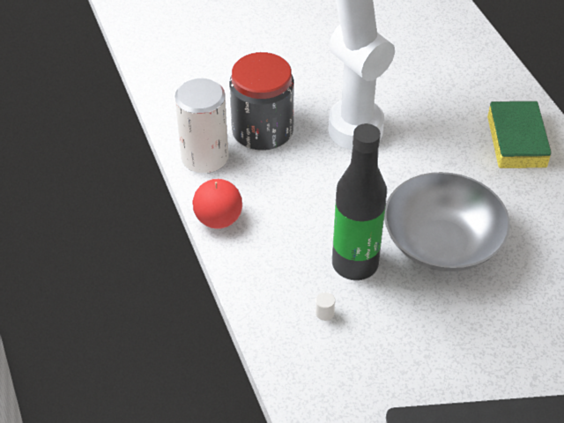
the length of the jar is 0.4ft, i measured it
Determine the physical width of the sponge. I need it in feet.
0.2
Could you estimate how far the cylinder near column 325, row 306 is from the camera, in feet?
3.8
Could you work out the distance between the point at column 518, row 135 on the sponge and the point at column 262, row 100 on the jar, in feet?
1.1
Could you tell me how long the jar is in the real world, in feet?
0.4
